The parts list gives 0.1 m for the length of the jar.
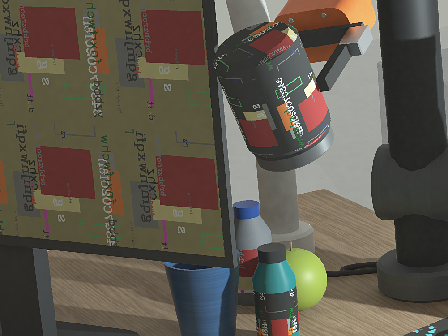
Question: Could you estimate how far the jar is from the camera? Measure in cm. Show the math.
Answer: Actual size = 10.0 cm (from the question)
Opposite edges: (246, 28), (302, 166)
Size in the image = √((302 - 246)² + (166 - 28)²) = 149 px
Focal length ≈ 1800 px
Depth = focal length · actual size / size in the image = 1800 · 10.0 / 149 = 120.8 cm
